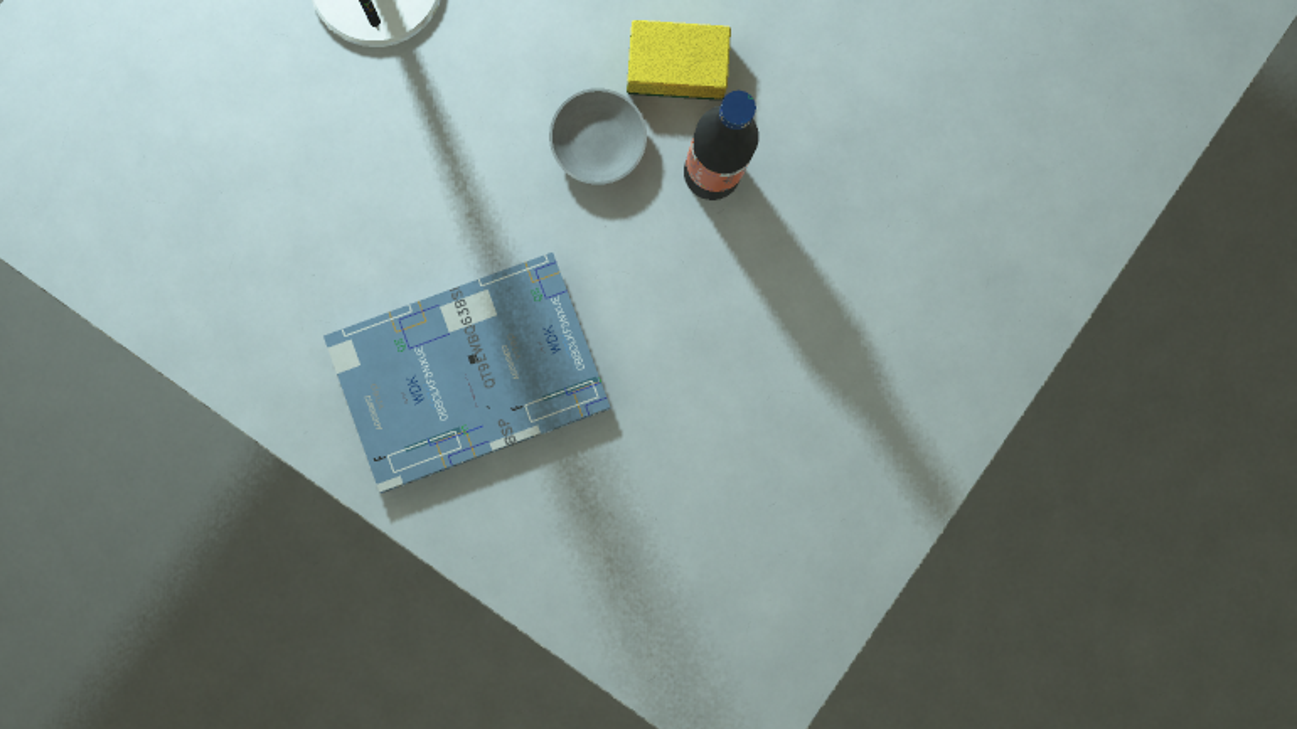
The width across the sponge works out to 10 cm.
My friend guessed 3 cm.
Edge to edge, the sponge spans 10 cm.
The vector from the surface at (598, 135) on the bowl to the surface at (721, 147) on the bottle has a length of 20 cm.
